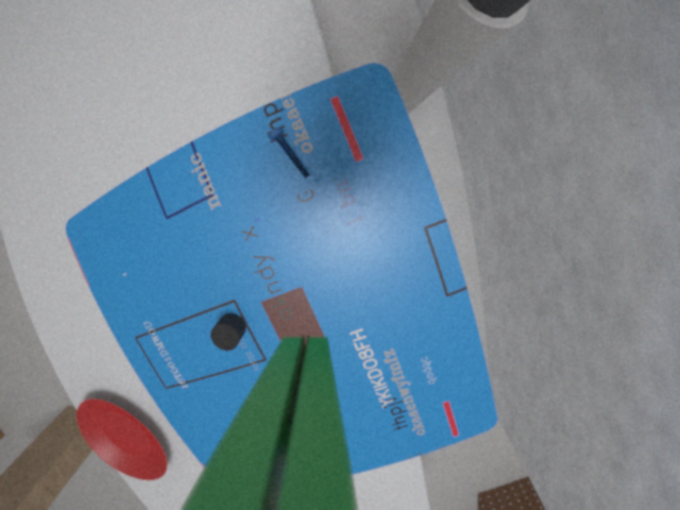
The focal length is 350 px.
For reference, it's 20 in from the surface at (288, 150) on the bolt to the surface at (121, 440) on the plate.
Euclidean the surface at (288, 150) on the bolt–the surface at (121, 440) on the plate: 20 in
